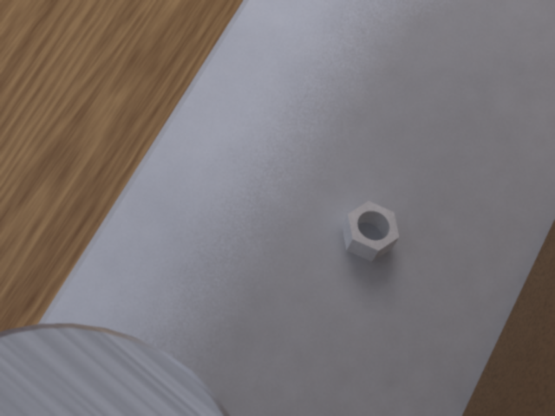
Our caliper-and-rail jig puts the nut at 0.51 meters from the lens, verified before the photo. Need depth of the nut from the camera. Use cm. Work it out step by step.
Depth ≈ 51.0 cm (your figure)
Answer: 51.0 cm
